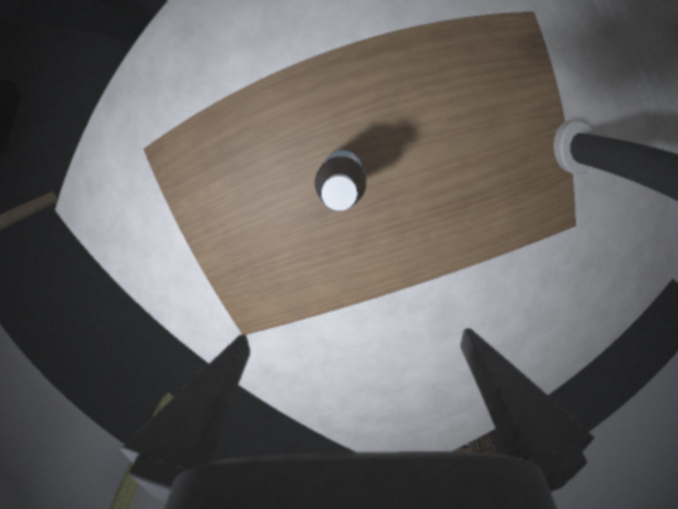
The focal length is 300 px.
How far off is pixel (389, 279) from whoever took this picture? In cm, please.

Around 46.5 centimeters

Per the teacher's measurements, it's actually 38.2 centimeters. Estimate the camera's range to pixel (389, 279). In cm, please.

38.2 centimeters

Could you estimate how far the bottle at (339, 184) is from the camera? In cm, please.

Around 20.5 centimeters

